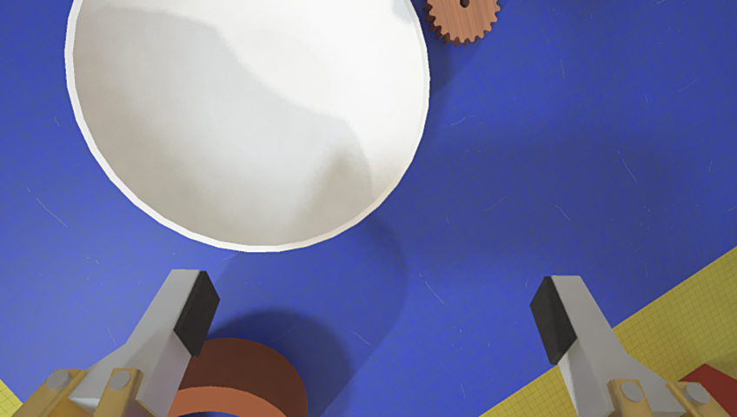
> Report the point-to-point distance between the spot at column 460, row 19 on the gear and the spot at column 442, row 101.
1.8 in or so.
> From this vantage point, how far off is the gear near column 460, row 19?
Roughly 8.1 in from the viewpoint.
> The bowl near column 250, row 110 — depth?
That's 7.9 in.
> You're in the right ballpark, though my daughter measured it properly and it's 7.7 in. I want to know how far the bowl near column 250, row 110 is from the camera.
The camera is 7.7 in from the bowl near column 250, row 110.
